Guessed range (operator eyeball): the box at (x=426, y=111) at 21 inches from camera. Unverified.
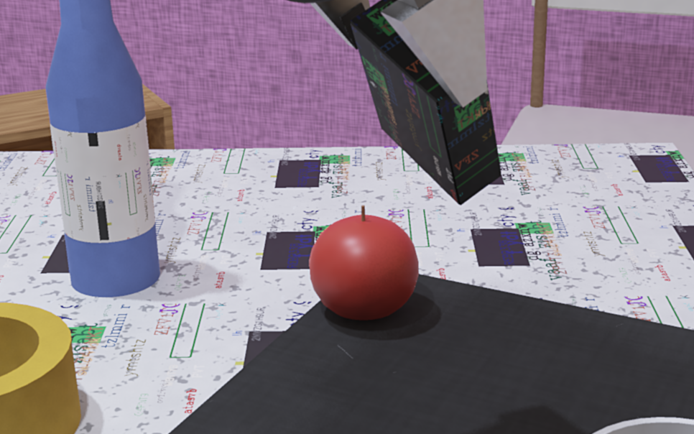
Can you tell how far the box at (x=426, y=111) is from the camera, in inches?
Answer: 19.7
